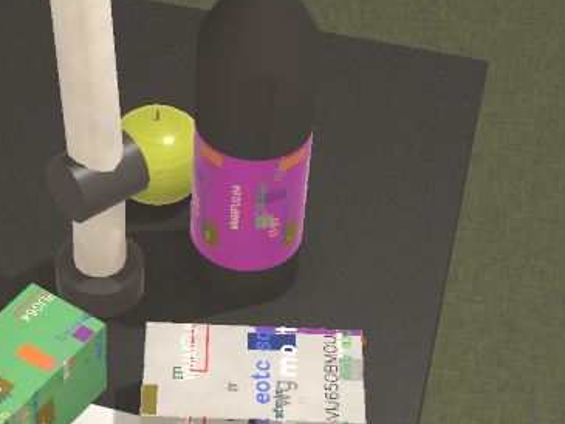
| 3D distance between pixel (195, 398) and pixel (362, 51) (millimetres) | 498 |
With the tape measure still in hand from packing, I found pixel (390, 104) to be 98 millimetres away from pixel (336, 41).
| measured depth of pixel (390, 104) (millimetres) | 1467 |
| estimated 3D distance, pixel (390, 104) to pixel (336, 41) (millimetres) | 98 |
